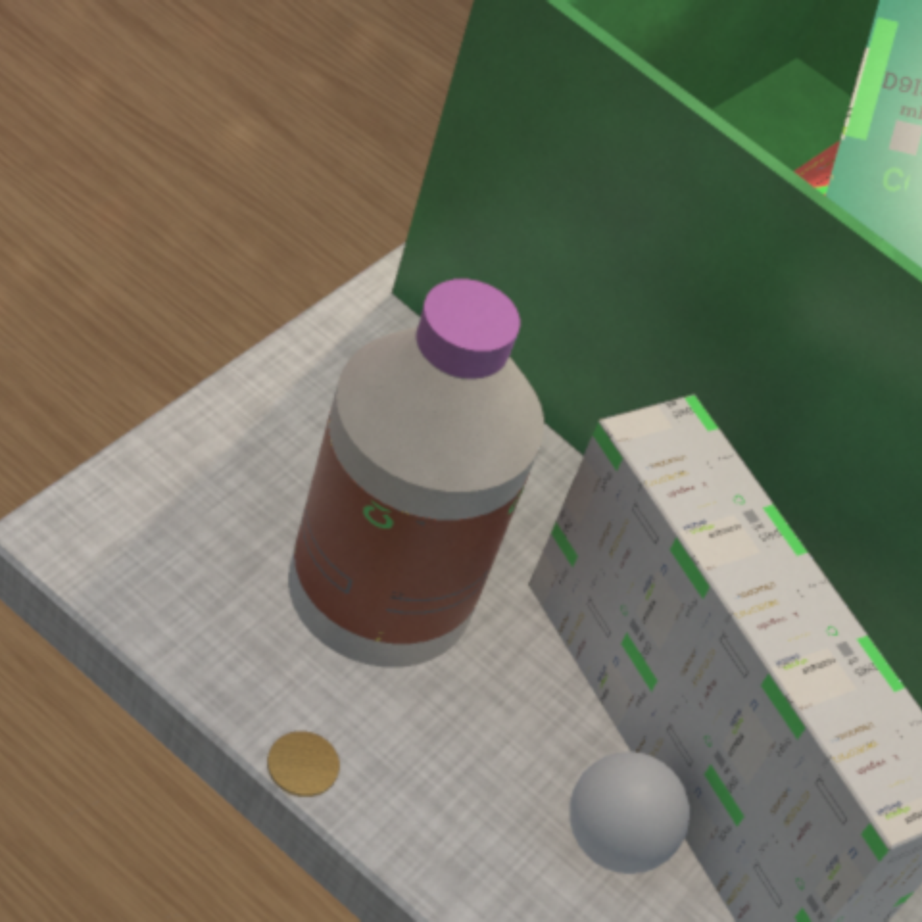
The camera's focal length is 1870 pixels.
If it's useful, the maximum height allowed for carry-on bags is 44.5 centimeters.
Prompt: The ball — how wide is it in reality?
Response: 3.9 centimeters

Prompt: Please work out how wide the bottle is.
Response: 6.6 centimeters

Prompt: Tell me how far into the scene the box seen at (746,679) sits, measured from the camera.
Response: 58.6 centimeters

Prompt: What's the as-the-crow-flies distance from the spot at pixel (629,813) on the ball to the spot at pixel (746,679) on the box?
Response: 5.9 centimeters

